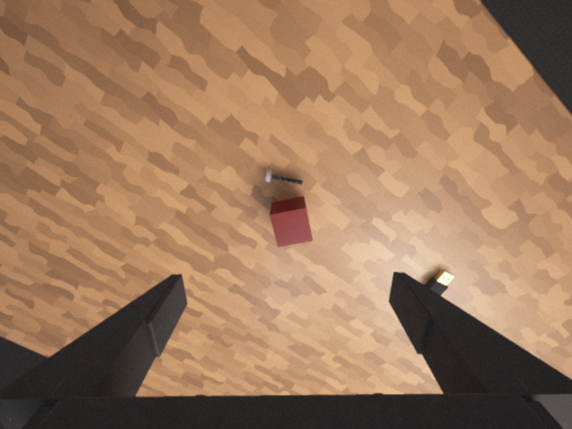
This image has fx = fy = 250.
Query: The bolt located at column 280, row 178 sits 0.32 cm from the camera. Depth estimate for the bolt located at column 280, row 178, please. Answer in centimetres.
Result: It looks closer to 20.5 cm, so I'd double-check that 0.32 cm.
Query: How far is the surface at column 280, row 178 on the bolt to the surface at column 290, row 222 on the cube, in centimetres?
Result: I'd say 3.8 cm.
